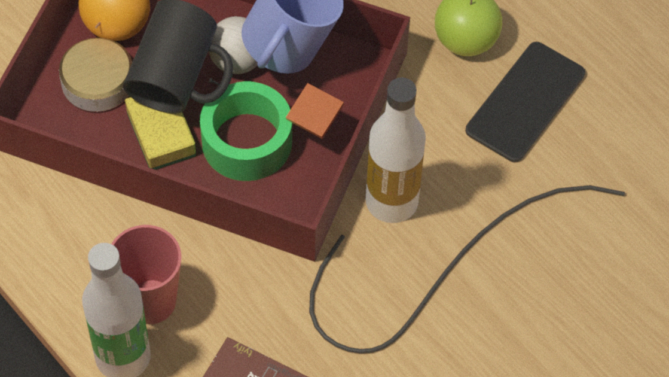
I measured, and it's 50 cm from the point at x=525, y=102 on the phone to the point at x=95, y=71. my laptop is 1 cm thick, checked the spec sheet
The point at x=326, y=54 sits 221 cm from the camera.
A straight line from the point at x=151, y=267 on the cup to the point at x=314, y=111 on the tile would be 26 cm long.
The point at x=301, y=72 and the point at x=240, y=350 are 40 cm apart.
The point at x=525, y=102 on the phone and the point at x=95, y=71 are 50 cm apart.
